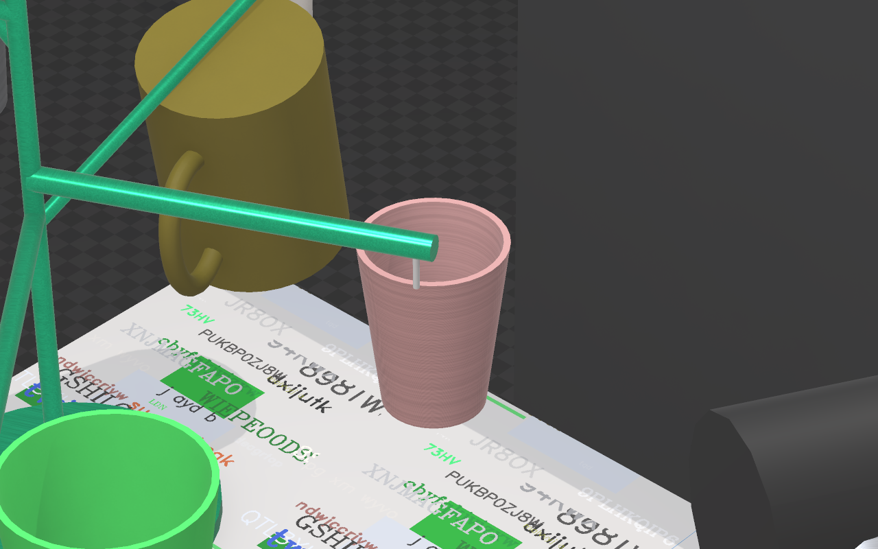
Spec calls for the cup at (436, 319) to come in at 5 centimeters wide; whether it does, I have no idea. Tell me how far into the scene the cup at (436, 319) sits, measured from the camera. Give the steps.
Physical size ≈ 5.7 cm
Edge pixels: (365, 302), (498, 323)
Size in pixels = √((498 - 365)² + (323 - 302)²) = 135 px
Focal length ≈ 3250 px
Depth = focal length · physical size / size in pixels = 3250 · 5.7 / 135 = 137.2 cm
